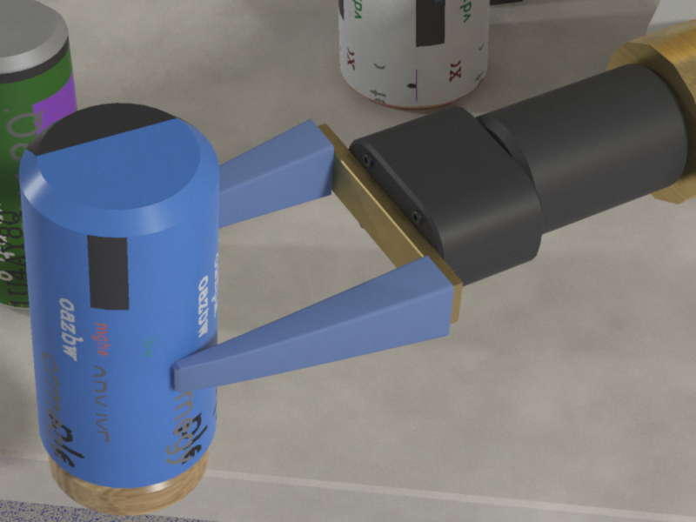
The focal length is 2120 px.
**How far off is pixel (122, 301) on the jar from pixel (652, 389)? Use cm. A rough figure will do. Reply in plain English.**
Approximately 30 centimetres.

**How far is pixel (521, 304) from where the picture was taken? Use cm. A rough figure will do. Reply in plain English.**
Approximately 93 centimetres.

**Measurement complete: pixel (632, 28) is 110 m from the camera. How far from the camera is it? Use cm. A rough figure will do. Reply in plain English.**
Roughly 109 centimetres. The 110 m figure must have the wrong number or unit.

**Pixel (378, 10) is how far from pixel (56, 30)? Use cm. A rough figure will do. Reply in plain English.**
I get 20 centimetres.

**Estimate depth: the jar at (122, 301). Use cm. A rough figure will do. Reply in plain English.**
Roughly 67 centimetres.

